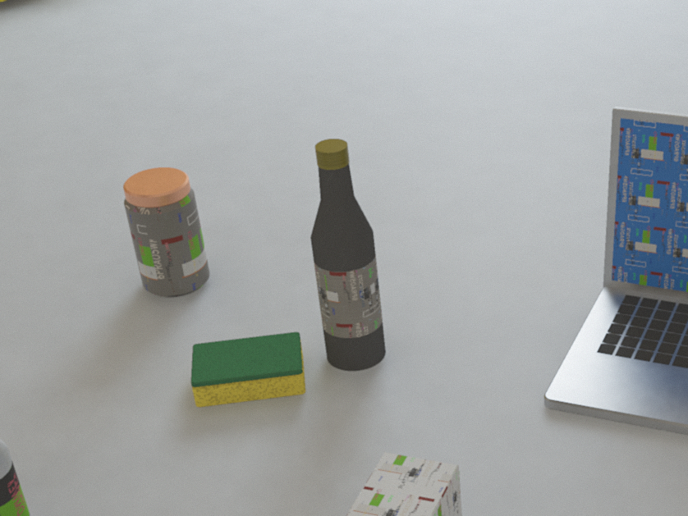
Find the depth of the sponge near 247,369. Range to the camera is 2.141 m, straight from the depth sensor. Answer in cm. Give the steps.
Distance from the camera = 214.1 cm, as given
There's nothing to calculate: the depth is 214.1 cm.
